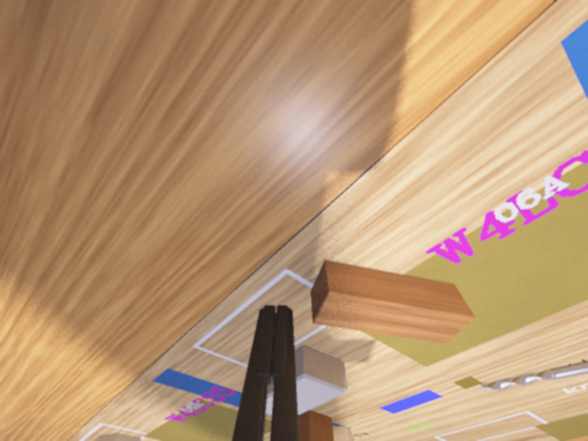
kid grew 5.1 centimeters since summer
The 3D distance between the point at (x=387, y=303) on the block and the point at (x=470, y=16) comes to 9.2 centimeters.
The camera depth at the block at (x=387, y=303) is 10.3 centimeters.
